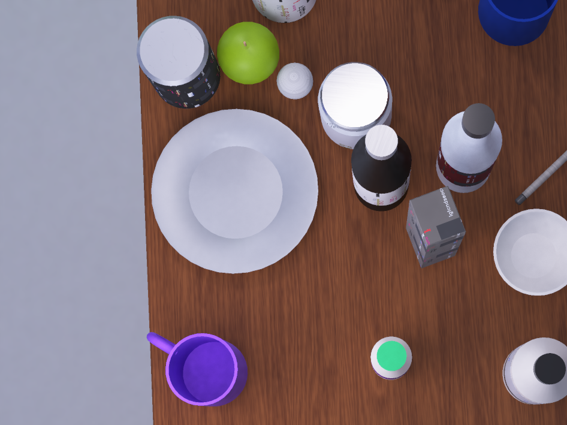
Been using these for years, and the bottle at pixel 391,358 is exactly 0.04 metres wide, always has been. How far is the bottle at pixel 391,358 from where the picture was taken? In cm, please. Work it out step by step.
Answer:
Actual size = 4.0 cm (your figure)
Edge pixels: (371, 358), (411, 358)
Size in pixels = 411 - 371 = 40 px
Focal length: about 1340 px
Depth = focal length * actual size / size in pixels = 1340 * 4.0 / 40 = 134.0 cm
